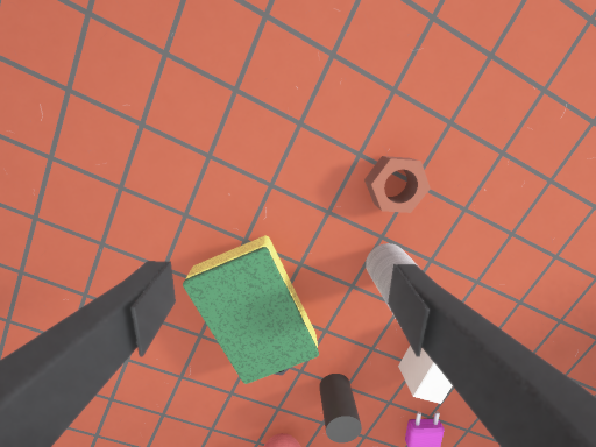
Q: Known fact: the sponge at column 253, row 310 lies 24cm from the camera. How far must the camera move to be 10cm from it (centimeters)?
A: 14cm
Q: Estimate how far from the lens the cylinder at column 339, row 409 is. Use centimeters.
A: 26.4cm
